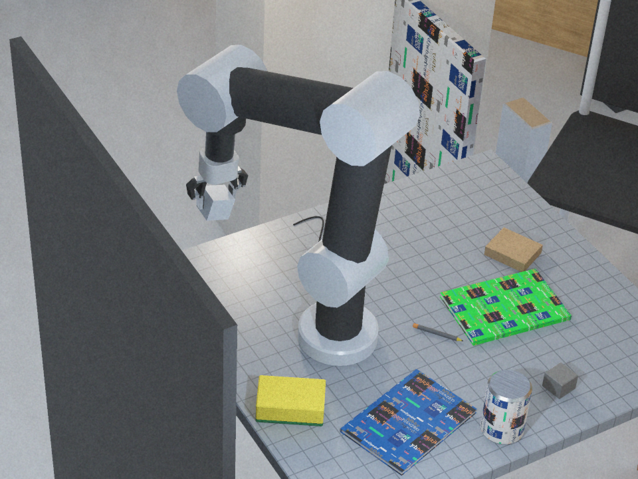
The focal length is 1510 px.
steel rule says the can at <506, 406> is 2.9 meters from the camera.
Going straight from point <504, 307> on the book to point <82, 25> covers 3.3 meters.
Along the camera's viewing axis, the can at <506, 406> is 2.9 meters out.
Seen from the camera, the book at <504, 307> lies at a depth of 3.3 meters.
